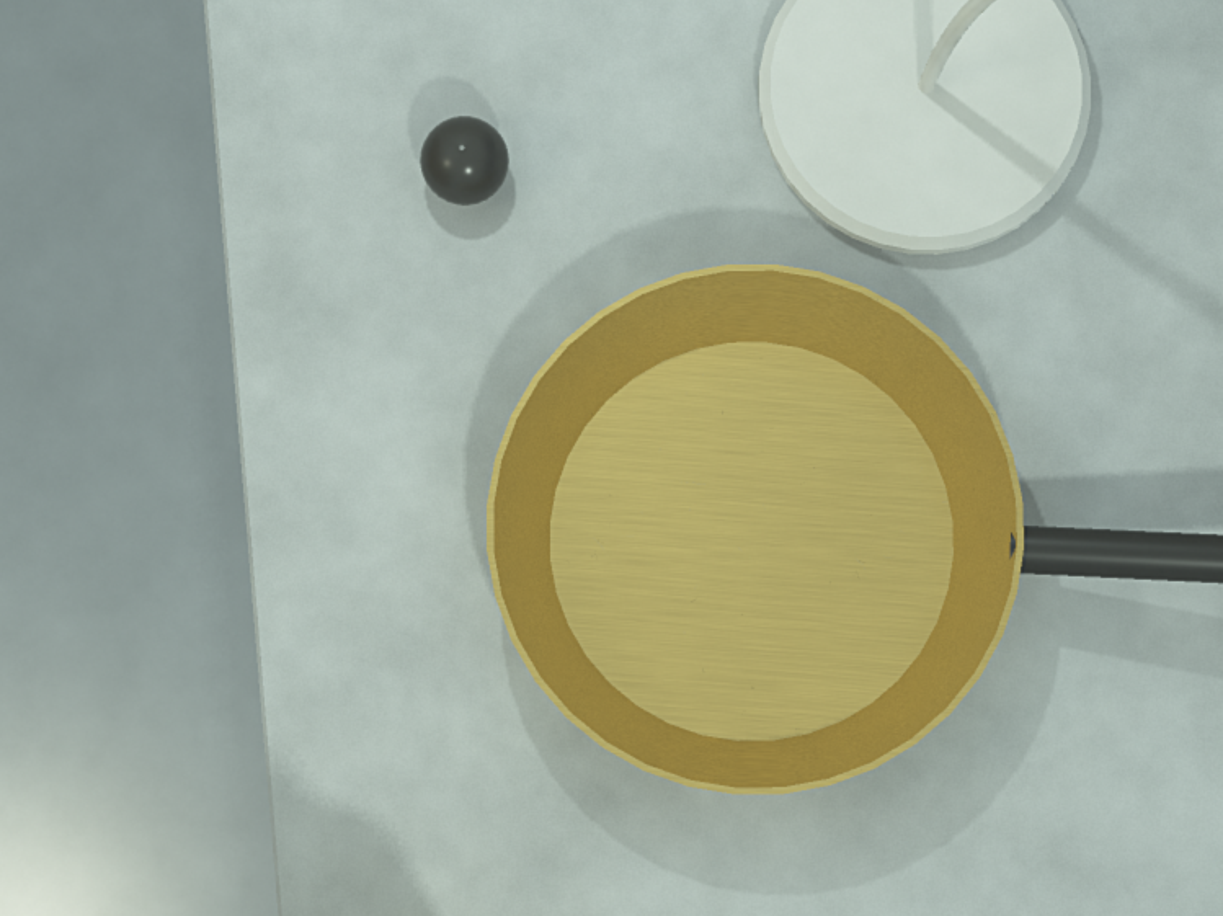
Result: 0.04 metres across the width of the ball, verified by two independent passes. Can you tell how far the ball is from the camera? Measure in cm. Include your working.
Real span ~ 4.0 cm (as stated)
Edges: (433, 129), (495, 192)
Span in the image = sqrt((495 - 433)**2 + (192 - 129)**2) = 88 px
Focal length ~ 2830 px
Distance = focal length * real span / span in the image = 2830 * 4.0 / 88 = 128.6 cm
